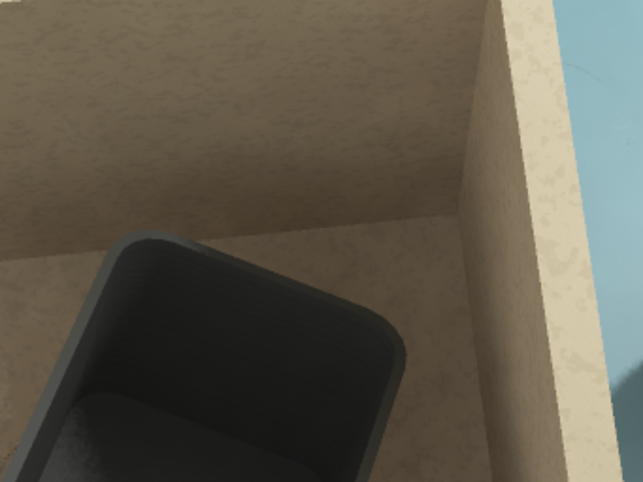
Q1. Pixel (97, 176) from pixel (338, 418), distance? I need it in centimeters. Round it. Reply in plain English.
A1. In the real scene, pixel (97, 176) and pixel (338, 418) are separated by 11 cm, point to point.

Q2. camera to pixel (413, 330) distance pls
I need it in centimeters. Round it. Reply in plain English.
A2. In camera coordinates, pixel (413, 330) has a depth of 88 cm.

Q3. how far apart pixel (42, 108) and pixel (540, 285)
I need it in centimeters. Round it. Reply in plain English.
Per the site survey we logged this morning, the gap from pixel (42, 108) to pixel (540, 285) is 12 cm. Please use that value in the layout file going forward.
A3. Measured in 3D, the distance from pixel (42, 108) to pixel (540, 285) is 12 cm.

